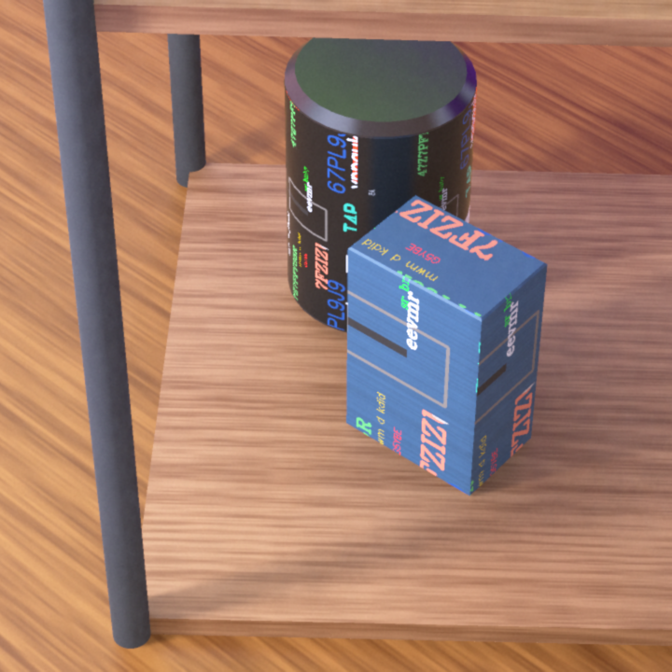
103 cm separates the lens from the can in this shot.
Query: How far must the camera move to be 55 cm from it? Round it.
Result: 48 cm
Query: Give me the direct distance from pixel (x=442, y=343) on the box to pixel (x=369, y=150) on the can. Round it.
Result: approximately 11 cm
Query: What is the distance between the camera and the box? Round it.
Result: approximately 99 cm
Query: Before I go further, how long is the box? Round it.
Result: approximately 13 cm
